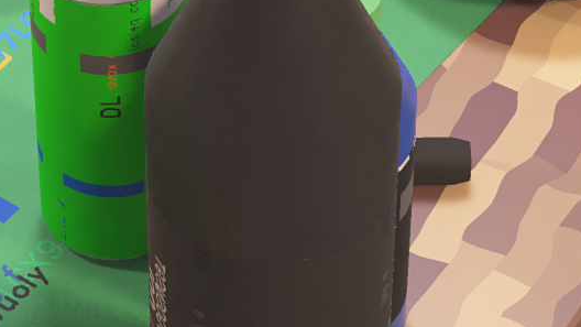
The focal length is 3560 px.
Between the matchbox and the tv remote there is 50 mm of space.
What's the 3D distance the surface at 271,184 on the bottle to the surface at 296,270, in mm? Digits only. 39
